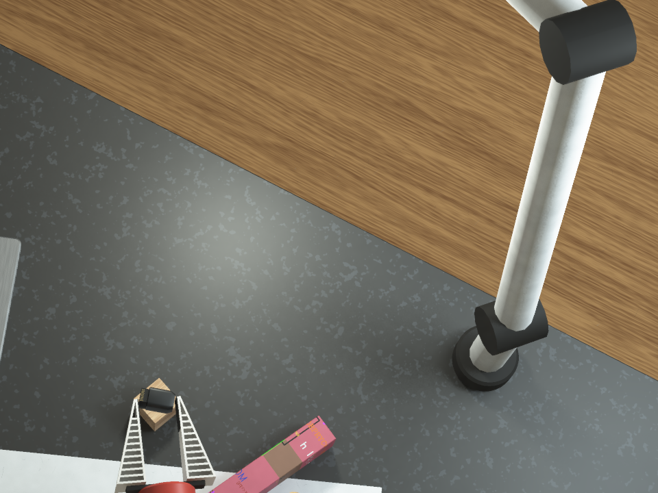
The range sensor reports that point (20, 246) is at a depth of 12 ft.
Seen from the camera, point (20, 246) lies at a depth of 12 ft.
